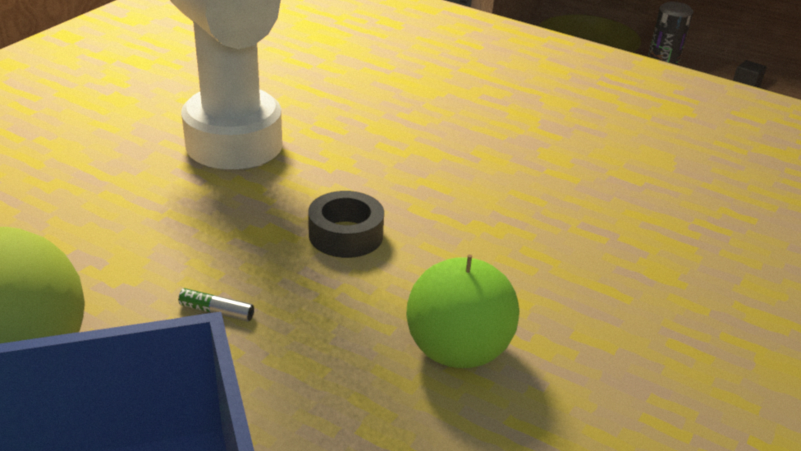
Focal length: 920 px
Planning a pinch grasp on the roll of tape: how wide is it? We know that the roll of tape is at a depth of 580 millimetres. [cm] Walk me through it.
Distance: about 58.0 cm (from the question)
Opposite edges: (308, 224), (383, 224)
Span in pixels = 383 - 308 = 75 px
Actual span = distance * span in pixels / focal length = 58.0 * 75 / 920 = 4.7 cm
